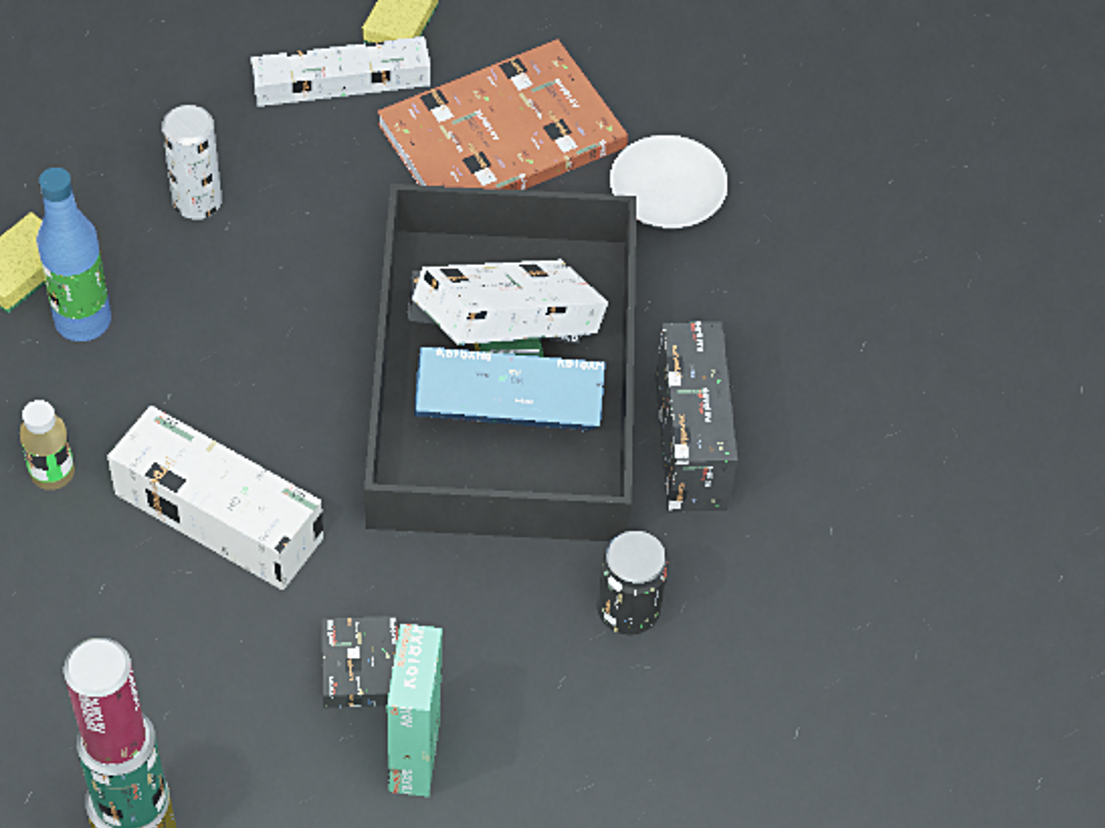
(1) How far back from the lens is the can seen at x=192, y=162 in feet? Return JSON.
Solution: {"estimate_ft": 8.3}
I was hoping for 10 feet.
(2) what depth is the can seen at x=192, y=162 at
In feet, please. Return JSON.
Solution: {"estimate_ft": 8.3}
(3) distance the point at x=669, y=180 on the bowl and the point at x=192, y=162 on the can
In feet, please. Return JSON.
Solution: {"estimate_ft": 1.7}
